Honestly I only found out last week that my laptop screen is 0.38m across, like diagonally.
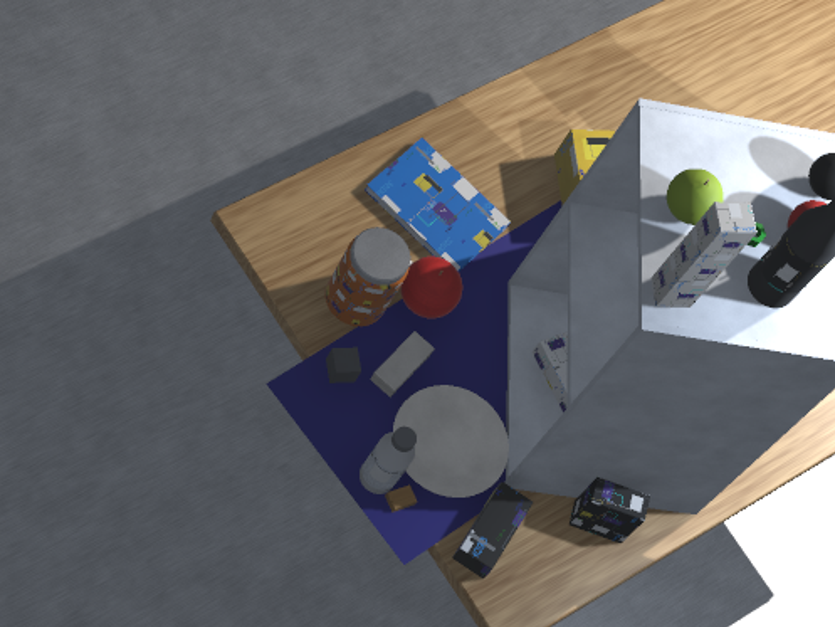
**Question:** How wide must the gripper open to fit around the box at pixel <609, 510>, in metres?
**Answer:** Approximately 0.09m.

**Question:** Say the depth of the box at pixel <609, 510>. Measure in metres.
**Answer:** Approximately 3.02m.

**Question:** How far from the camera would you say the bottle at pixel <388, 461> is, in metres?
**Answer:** Approximately 2.94m.

